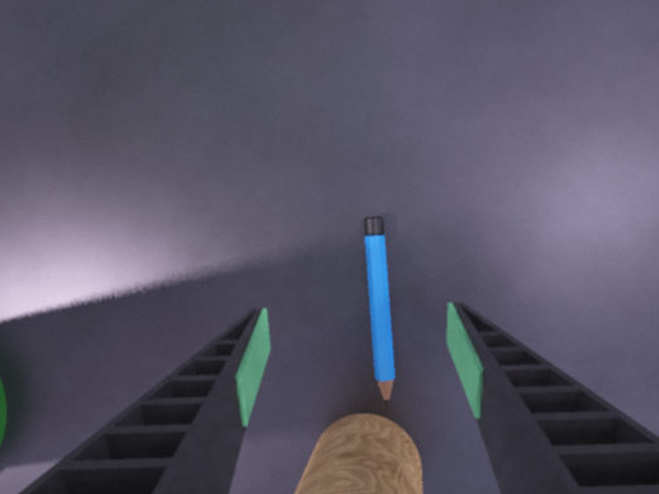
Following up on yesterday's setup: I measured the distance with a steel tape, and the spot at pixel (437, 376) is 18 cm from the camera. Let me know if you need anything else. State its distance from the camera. 18 cm
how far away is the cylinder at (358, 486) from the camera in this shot 13.2 cm
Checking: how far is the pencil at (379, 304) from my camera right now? 17.6 cm
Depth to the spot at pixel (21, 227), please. 21 cm
